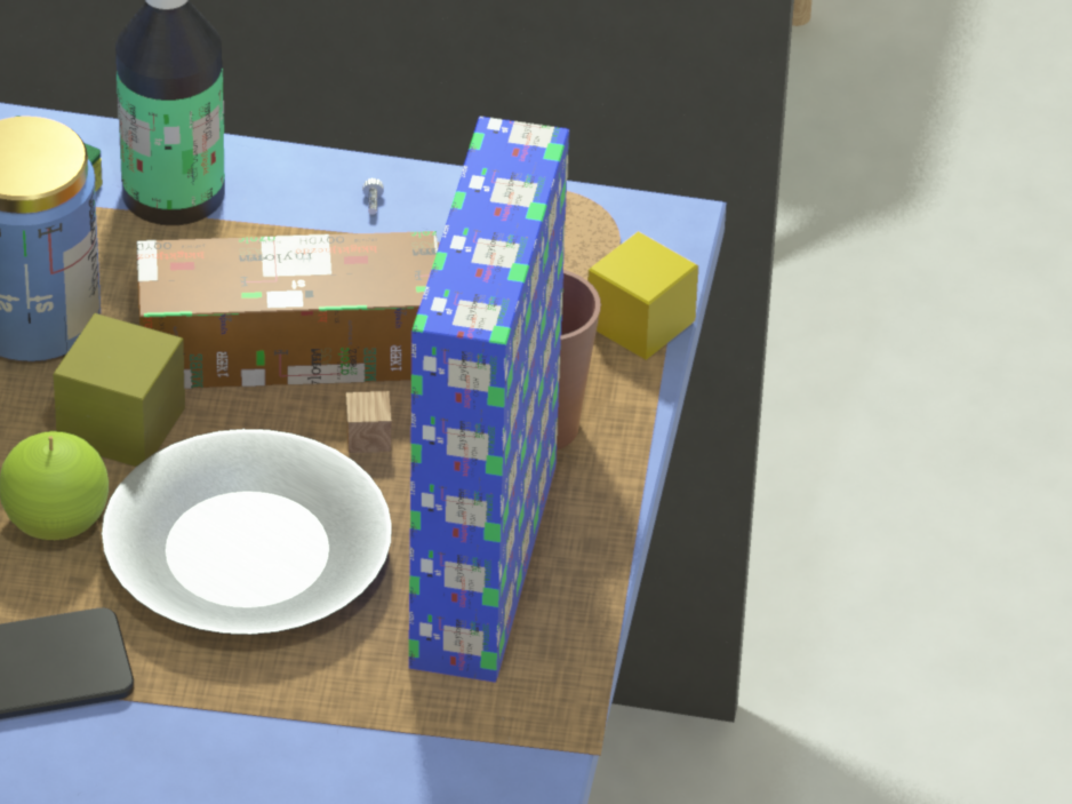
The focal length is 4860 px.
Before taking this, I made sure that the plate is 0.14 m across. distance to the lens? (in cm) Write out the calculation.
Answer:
Real span ≈ 14.0 cm (from the question)
Endpoints: (103, 531), (390, 531)
Apparent span = 390 − 103 = 287 px
Distance from the camera = focal length × real span ÷ apparent span = 4860 × 14.0 ÷ 287 = 237.1 cm
